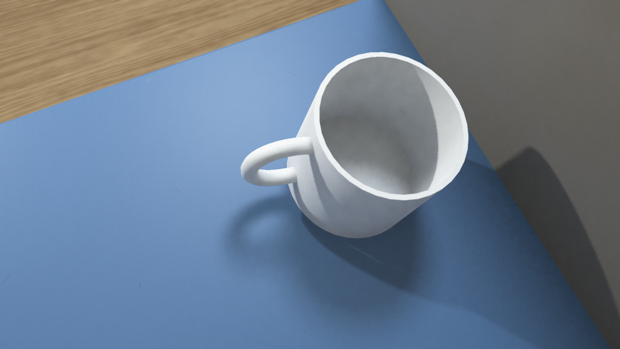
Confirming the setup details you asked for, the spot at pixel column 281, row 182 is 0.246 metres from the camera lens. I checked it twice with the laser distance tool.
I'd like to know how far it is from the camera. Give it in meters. 0.246
